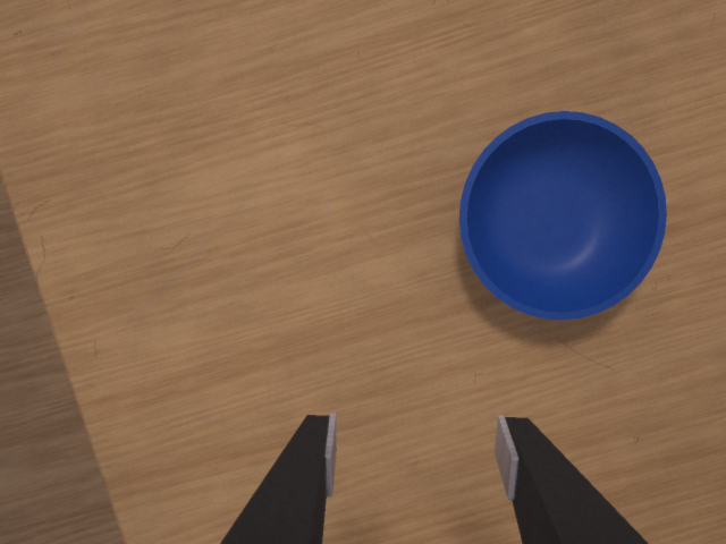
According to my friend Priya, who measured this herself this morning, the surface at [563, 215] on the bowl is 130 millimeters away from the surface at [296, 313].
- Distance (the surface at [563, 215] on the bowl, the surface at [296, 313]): 130 millimeters
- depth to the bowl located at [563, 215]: 278 millimeters
